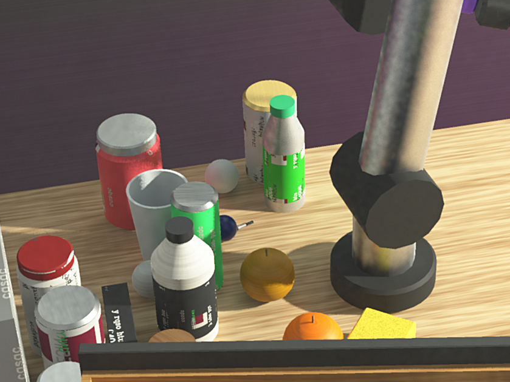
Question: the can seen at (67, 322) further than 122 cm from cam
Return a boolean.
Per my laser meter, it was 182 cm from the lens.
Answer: true

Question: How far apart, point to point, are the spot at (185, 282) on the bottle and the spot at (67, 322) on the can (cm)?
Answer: 19 cm

